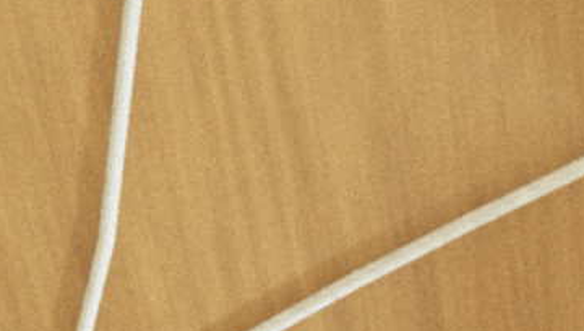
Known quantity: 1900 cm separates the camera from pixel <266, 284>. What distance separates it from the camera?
1900 cm can't be right. It looks like about 15.9 cm.
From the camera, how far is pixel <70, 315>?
around 15.4 cm
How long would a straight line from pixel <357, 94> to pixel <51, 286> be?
around 6.9 cm
